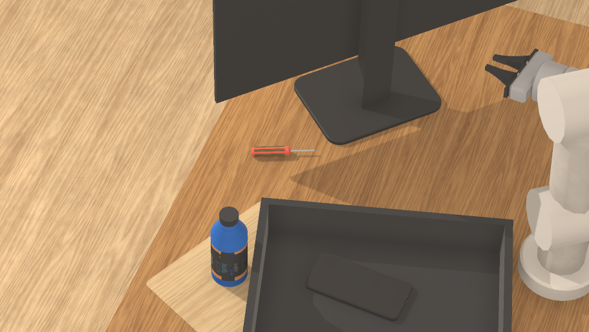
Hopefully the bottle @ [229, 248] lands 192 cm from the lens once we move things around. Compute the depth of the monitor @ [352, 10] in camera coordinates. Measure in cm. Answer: ~278 centimeters
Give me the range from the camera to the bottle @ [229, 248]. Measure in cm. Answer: ~262 centimeters
